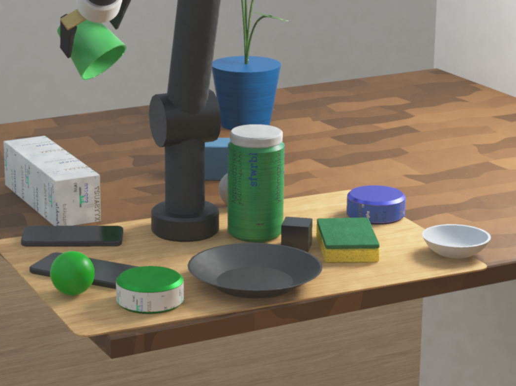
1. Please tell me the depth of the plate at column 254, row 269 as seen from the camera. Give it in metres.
Approximately 2.11 metres
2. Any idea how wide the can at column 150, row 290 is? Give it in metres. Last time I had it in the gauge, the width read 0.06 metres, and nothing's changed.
0.06 metres
